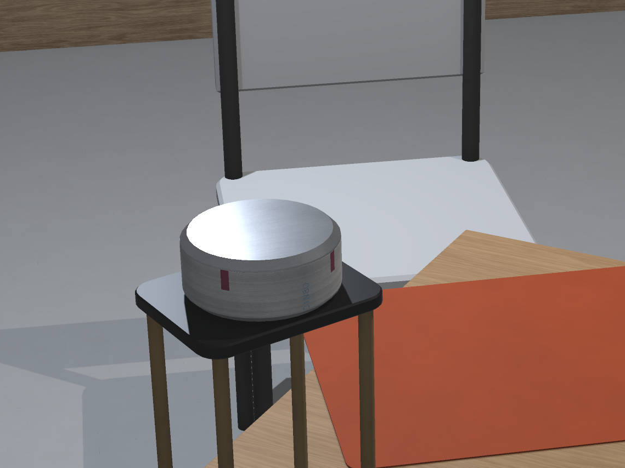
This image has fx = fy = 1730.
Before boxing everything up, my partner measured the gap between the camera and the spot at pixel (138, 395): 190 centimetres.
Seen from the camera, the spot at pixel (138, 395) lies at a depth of 190 centimetres.
